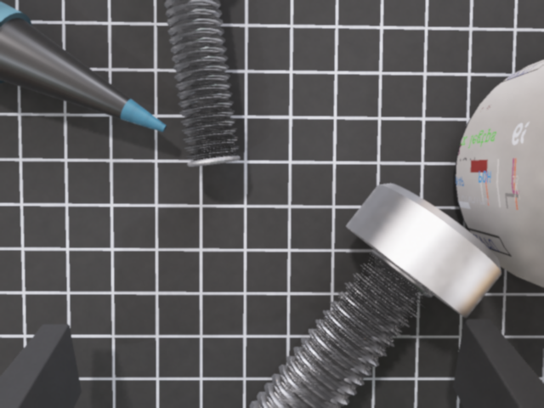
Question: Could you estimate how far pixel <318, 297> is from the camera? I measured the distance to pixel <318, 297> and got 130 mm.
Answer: 130 mm

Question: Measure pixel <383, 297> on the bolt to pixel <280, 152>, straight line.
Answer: 45 mm

